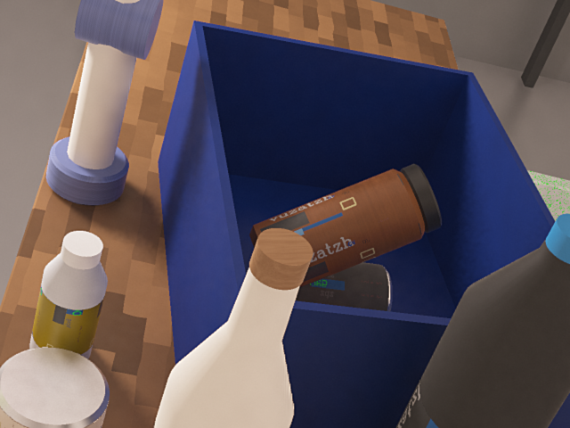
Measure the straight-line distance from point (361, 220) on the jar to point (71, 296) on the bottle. about 9.3 inches
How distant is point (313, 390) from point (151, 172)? about 15.7 inches
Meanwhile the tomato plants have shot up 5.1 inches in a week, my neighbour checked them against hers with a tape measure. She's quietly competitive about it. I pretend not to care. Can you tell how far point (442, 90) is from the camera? about 43.2 inches
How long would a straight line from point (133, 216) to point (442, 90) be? about 13.7 inches
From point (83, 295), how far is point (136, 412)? about 4.2 inches
